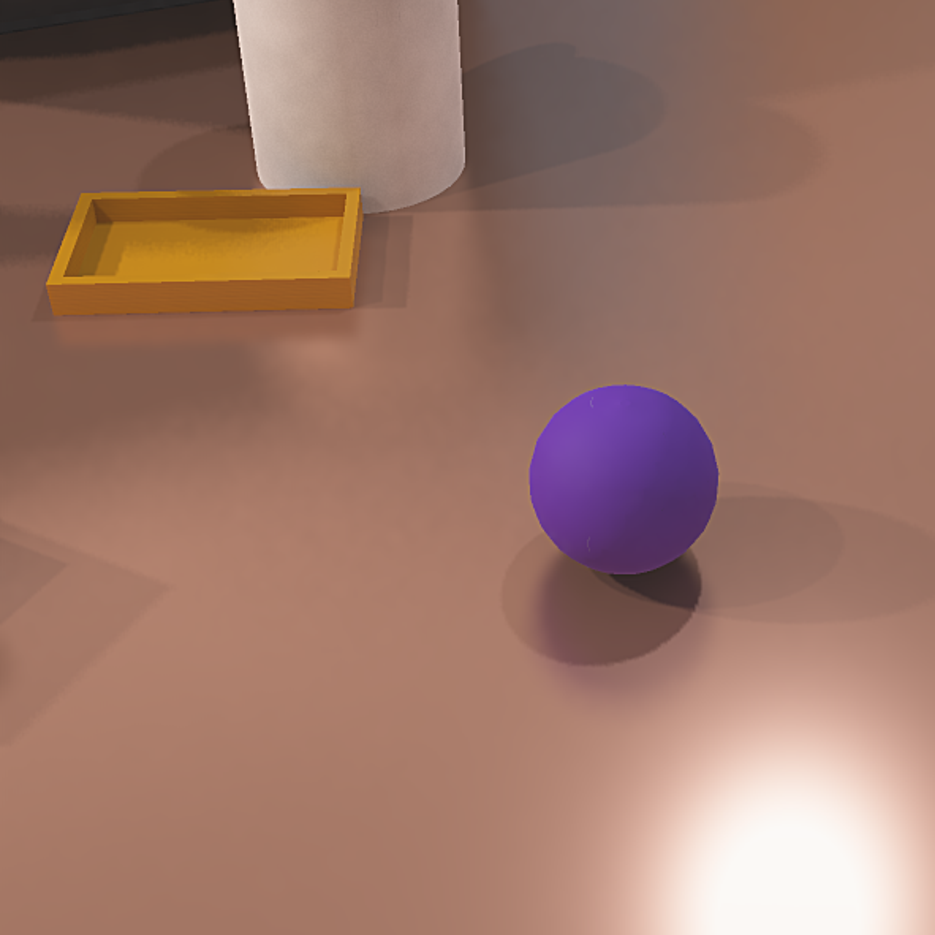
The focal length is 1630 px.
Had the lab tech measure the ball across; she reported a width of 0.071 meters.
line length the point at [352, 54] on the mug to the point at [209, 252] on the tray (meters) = 0.123
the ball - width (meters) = 0.071
